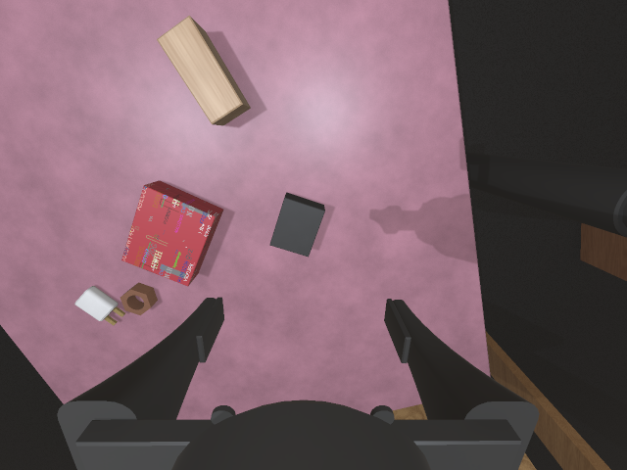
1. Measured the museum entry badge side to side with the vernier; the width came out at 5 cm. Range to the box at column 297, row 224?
36 cm.
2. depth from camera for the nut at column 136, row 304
43 cm.
